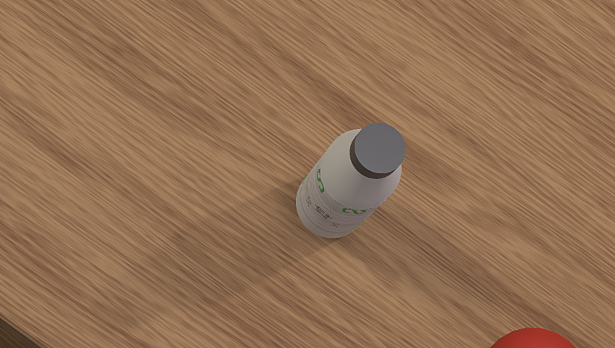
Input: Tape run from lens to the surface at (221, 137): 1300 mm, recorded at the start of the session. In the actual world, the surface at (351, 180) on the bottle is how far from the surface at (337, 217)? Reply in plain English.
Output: Taking depth into account, the surface at (351, 180) on the bottle and the surface at (337, 217) are 75 mm apart.
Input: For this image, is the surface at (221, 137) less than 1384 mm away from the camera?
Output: yes
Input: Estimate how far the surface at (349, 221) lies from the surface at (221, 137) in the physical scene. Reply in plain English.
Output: Going straight from the surface at (221, 137) to the surface at (349, 221) covers 144 mm.
